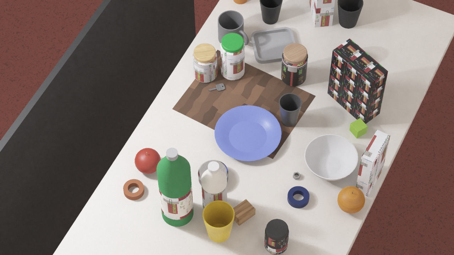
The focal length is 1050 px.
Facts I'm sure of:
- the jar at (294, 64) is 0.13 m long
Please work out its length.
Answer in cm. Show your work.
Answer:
Actual size ≈ 13.0 cm (as stated)
Answer: 13.0 cm
